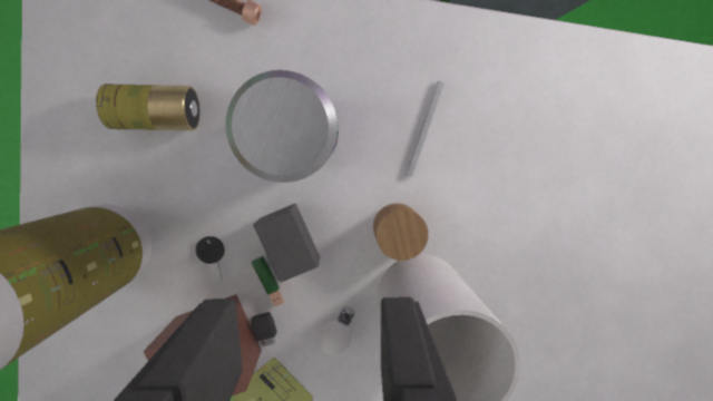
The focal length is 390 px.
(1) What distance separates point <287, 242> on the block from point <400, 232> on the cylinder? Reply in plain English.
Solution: I'd say 8.6 cm.
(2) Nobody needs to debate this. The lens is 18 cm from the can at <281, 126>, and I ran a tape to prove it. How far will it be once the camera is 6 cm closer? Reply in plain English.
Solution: That comes to 12 cm.
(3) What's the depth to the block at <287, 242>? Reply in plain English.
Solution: The depth is 29.5 cm.
